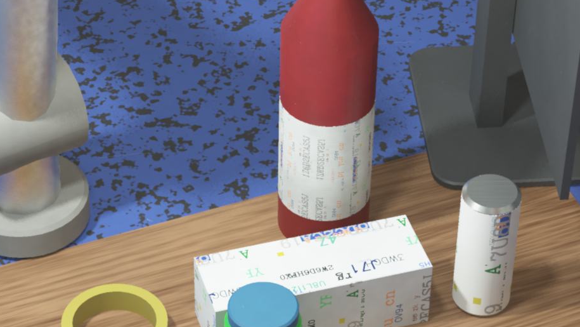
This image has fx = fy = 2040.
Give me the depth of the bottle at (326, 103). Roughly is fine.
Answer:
The depth is 1.8 metres.
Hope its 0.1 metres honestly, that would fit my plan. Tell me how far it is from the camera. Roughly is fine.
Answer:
1.8 metres.
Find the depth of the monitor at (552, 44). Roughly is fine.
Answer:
It's roughly 1.8 metres from the lens.
